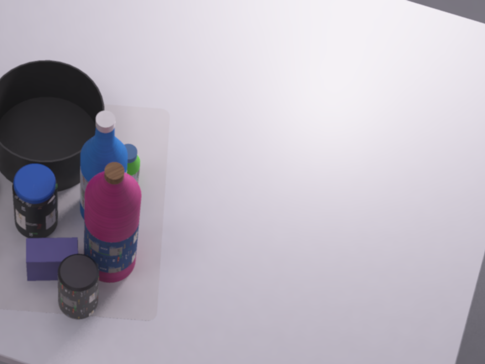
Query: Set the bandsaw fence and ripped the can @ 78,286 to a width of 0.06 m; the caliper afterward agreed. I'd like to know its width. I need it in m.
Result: 0.06 m.
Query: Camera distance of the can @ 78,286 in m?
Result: Approx. 2.24 m.
